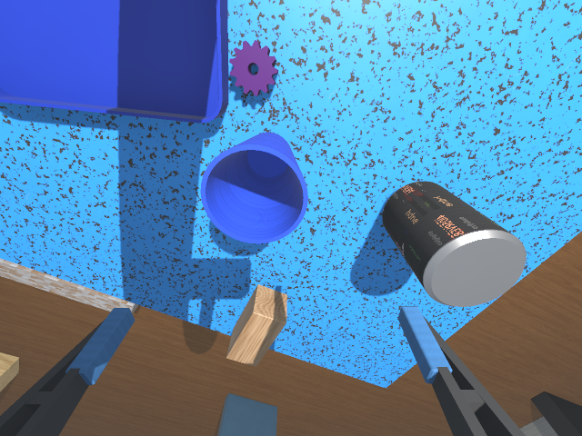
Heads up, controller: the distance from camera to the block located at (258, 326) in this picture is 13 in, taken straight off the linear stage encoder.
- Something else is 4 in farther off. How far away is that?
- 17 in
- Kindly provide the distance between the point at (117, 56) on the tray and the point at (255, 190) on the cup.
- 6.9 in
